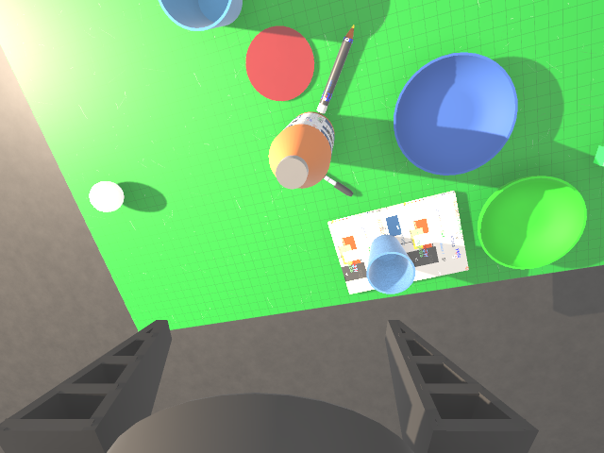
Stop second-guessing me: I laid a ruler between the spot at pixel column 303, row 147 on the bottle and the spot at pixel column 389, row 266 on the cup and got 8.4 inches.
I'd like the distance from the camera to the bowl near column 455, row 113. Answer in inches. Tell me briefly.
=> The camera is 15.5 inches from the bowl near column 455, row 113.
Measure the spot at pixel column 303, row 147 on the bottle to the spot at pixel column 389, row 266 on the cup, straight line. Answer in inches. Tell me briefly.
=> The answer is 8.4 inches.
